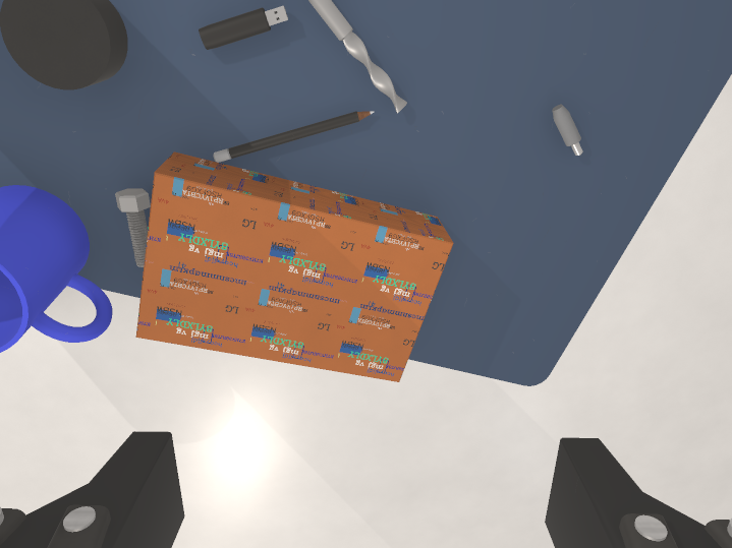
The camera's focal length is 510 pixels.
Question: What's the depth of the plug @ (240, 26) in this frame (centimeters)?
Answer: Roughly 30.5 cm from the viewpoint.

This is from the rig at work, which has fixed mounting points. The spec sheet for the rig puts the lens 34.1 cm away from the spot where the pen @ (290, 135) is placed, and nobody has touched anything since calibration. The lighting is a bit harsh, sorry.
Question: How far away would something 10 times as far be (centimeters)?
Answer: That comes to 341 cm.

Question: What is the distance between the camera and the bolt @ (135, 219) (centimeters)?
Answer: It's 35 cm away.

